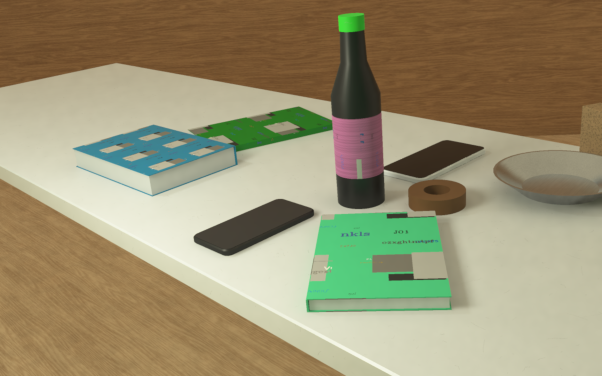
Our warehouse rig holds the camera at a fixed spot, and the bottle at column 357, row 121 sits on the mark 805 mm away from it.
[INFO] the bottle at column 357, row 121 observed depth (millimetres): 805
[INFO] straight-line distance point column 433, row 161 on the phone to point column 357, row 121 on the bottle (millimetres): 200
